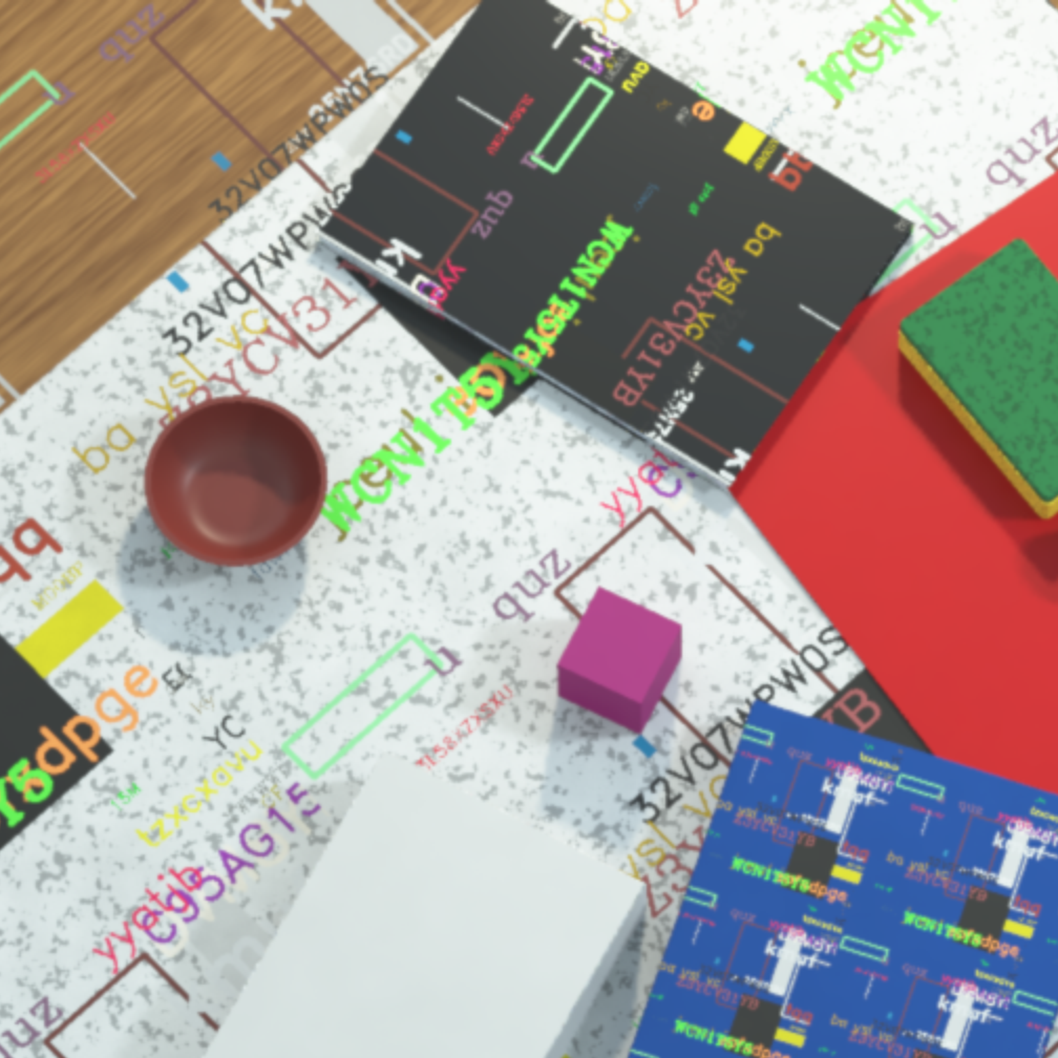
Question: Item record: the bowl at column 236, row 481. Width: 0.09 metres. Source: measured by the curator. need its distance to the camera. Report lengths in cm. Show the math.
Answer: Real size = 9.0 cm, as given
Opposite edges: (173, 542), (297, 417)
Size in pixels = √((297 − 173)² + (542 − 417)²) = 176 px
Focal length ≈ 8870 px
Depth = focal length × real size / size in pixels = 8870 × 9.0 / 176 = 453.6 cm
